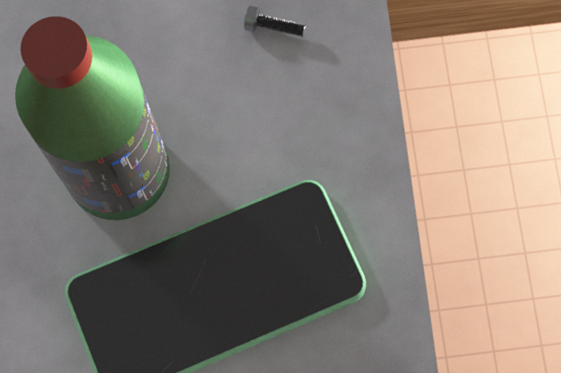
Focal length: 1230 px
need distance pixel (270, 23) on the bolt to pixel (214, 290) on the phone 6.5 inches
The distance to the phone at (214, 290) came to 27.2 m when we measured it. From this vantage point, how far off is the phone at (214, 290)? That 27.2 m doesn't fit this picture. I'd estimate 27.2 inches.
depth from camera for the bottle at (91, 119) 23.1 inches
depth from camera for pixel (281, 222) 27.6 inches
